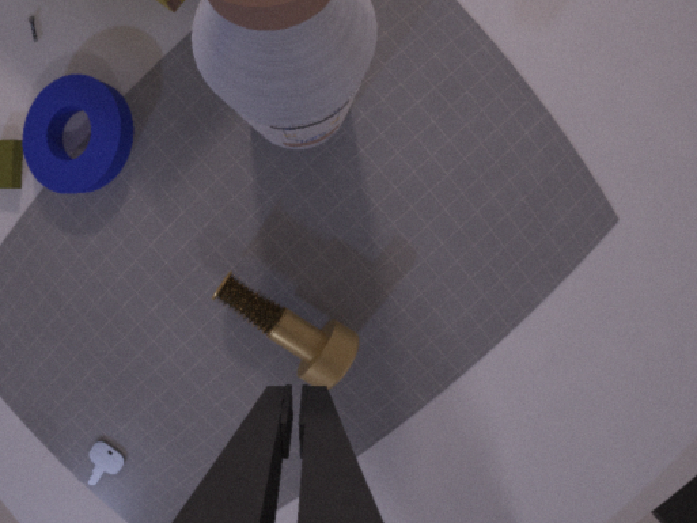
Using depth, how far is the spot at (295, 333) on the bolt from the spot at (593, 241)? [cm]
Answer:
about 19.9 centimetres
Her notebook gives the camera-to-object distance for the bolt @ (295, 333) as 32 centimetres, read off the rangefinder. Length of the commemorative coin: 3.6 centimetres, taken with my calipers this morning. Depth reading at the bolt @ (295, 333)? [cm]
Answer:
32 centimetres
